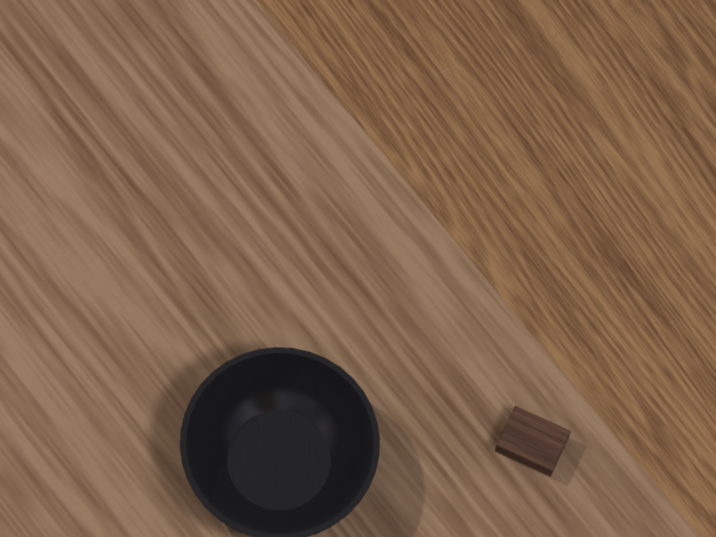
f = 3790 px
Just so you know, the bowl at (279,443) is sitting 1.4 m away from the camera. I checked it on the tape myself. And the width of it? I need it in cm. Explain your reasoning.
Distance = 140.0 cm (from the question)
Endpoints: (210, 374), (349, 512)
Apparent span = √((349 - 210)² + (512 - 374)²) = 196 px
True span = distance · apparent span / focal length = 140.0 · 196 / 3790 = 7.2 cm
